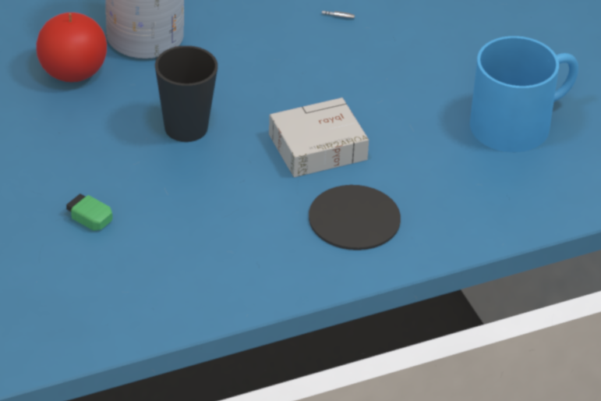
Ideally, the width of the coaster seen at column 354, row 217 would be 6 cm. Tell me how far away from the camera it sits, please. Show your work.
Physical size ≈ 9.3 cm
Edges: (309, 217), (400, 217)
Size in the image = 400 - 309 = 91 px
Focal length ≈ 2300 px
Distance = focal length · physical size / size in the image = 2300 · 9.3 / 91 = 235.1 cm
